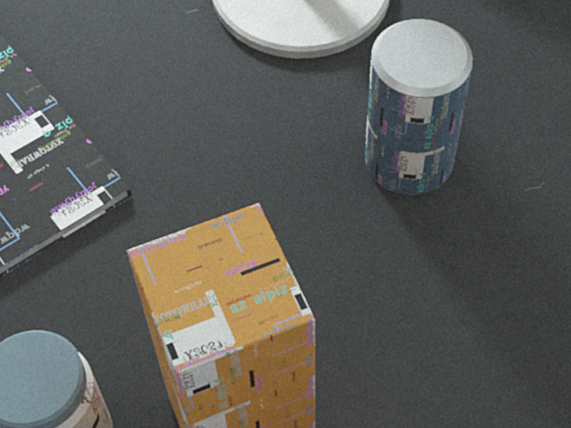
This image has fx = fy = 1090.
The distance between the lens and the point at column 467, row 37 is 0.869 m.
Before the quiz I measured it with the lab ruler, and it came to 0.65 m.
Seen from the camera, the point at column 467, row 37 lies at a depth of 0.65 m.
